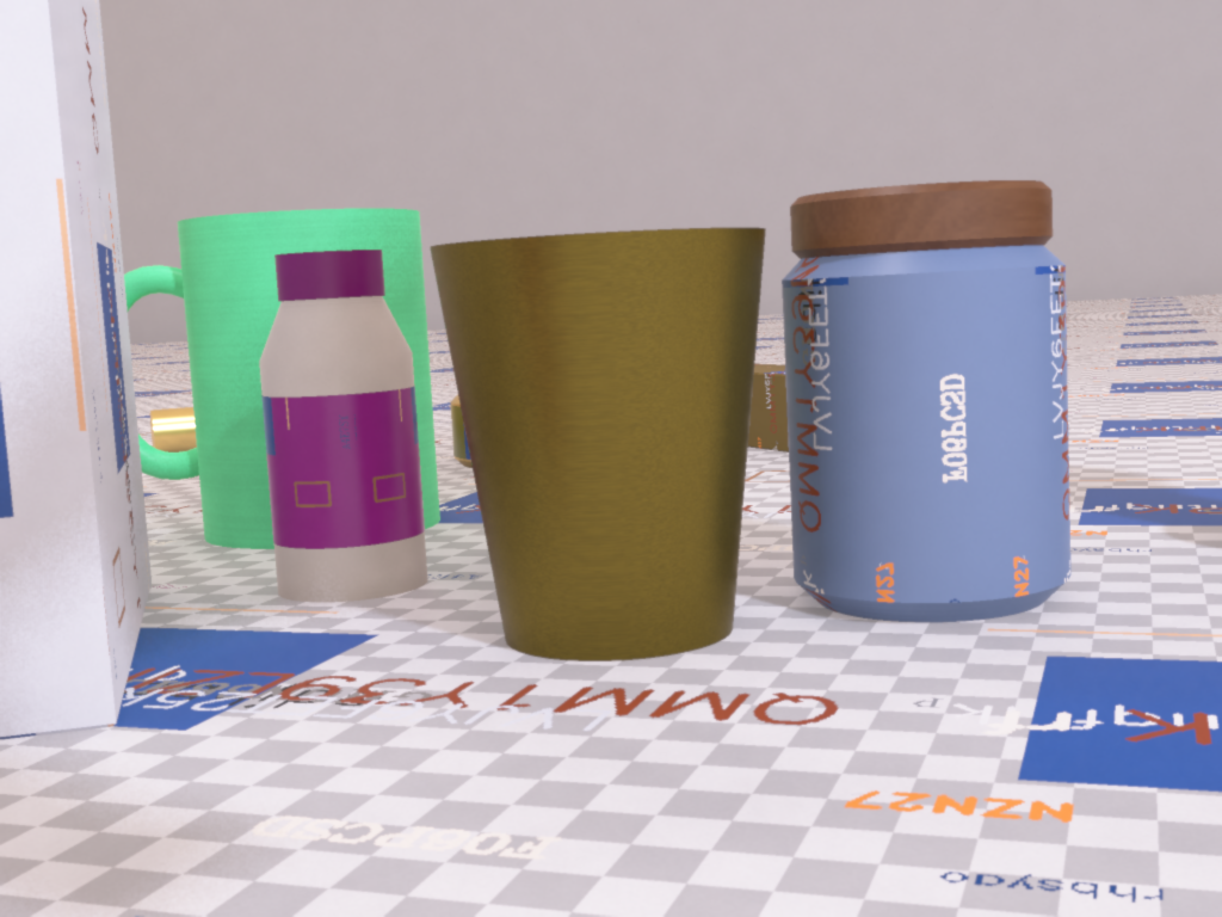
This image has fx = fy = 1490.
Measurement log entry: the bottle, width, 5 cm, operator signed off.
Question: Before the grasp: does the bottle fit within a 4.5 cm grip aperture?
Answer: no

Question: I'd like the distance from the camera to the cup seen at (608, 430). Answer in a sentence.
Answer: In camera coordinates, the cup seen at (608, 430) has a depth of 38 cm.

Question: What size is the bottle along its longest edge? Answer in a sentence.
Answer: The longest visible dimension of the bottle is 11.5 cm.

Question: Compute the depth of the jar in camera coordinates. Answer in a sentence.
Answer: Seen from the camera, the jar lies at a depth of 40.4 cm.

